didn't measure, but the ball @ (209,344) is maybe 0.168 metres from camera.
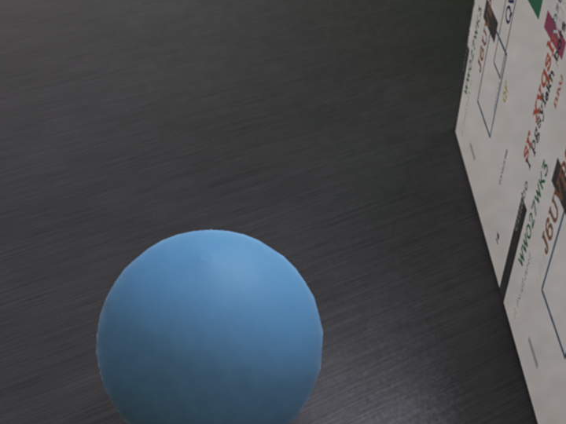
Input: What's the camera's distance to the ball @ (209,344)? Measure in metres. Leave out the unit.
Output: 0.213
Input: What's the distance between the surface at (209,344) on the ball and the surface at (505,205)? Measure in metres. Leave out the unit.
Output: 0.146
